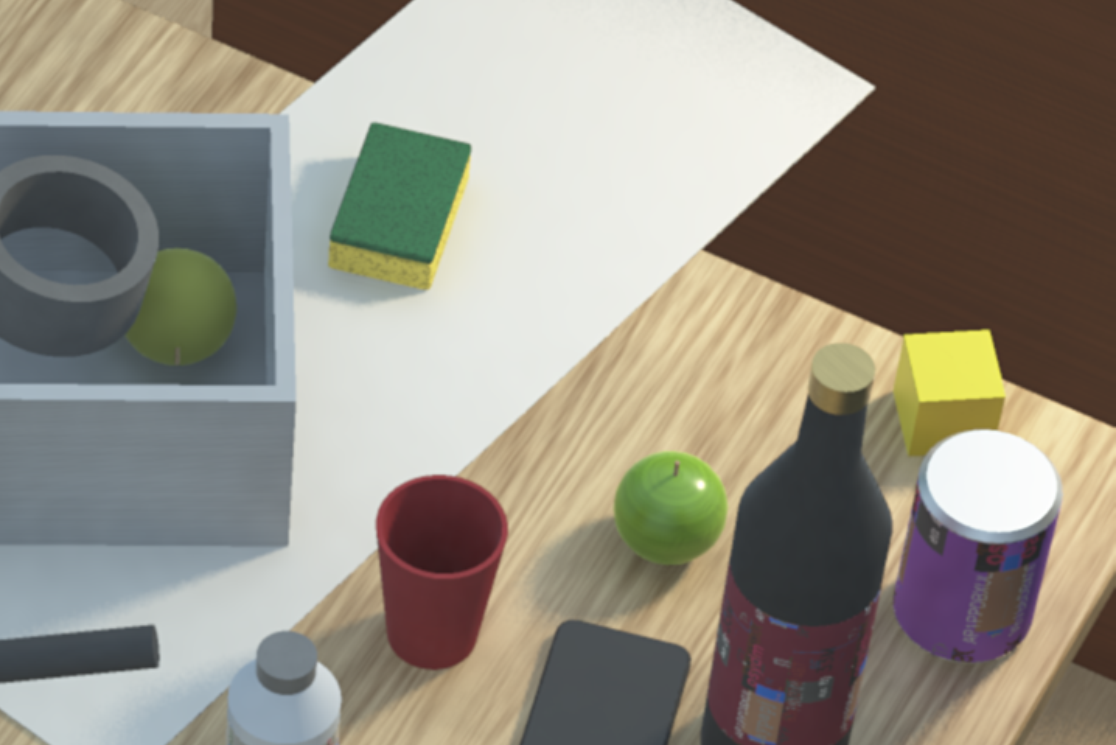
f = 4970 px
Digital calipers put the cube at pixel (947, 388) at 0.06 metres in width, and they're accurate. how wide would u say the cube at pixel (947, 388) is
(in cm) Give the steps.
Real size = 6.0 cm (given)
There's nothing to calculate: the width is 6.0 cm.
